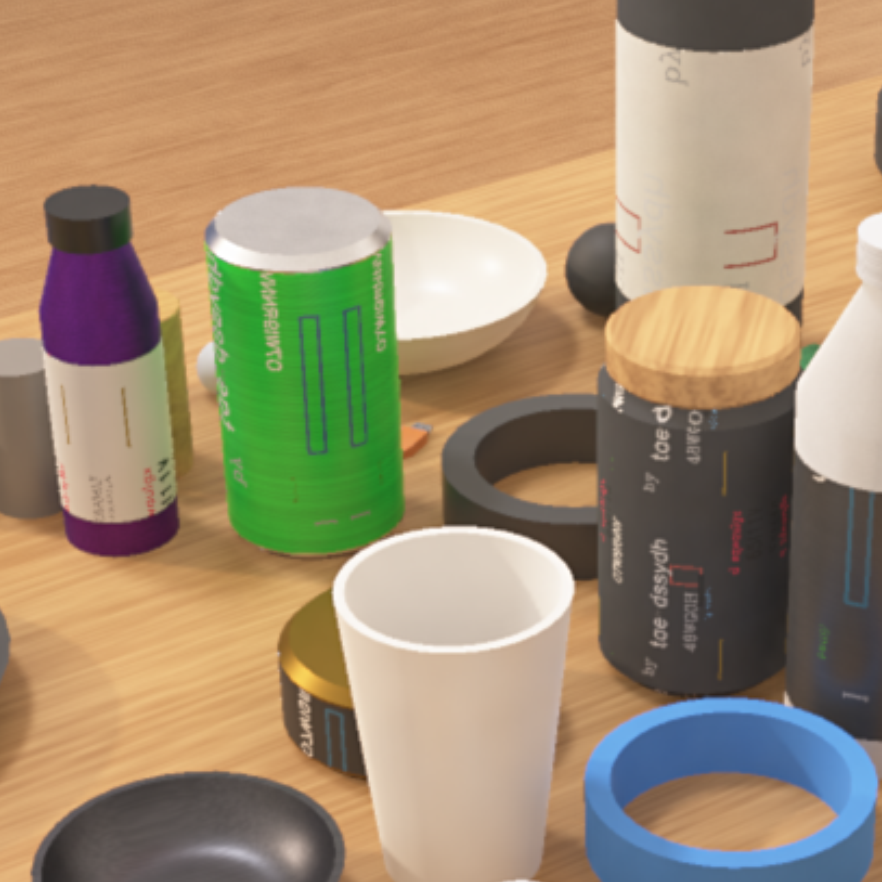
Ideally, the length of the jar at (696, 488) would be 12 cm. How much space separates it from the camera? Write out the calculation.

Physical size ≈ 13.7 cm
Edge pixels: (699, 287), (699, 696)
Size in the image = 696 - 287 = 409 px
Focal length ≈ 2890 px
Depth = focal length · physical size / size in the image = 2890 · 13.7 / 409 = 96.8 cm
